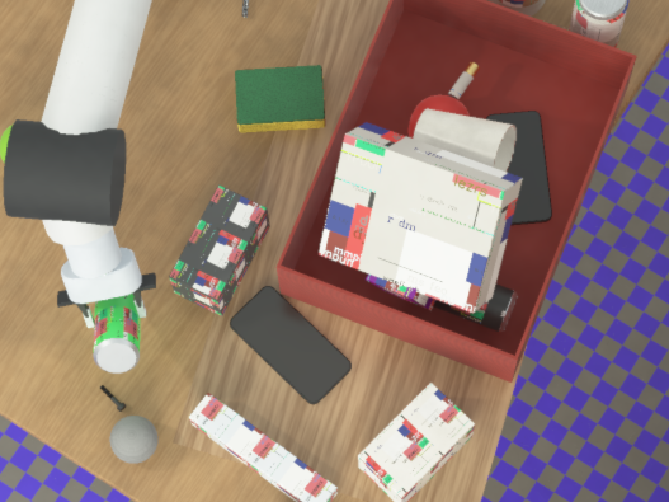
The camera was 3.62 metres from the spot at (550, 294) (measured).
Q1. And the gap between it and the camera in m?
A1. No need to estimate: it's 3.62 metres.

